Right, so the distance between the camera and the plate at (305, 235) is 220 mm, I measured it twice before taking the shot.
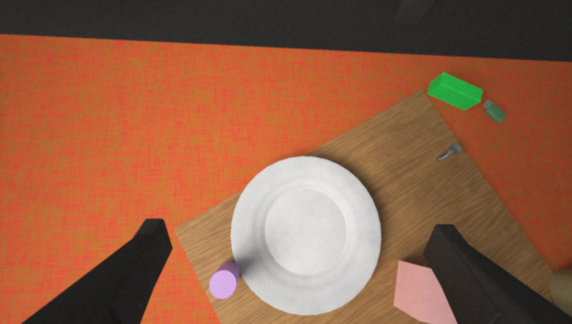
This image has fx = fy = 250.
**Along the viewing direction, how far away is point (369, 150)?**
~249 mm

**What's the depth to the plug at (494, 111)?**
~274 mm

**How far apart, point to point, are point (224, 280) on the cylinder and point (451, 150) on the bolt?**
~241 mm

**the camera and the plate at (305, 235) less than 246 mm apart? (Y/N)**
Y

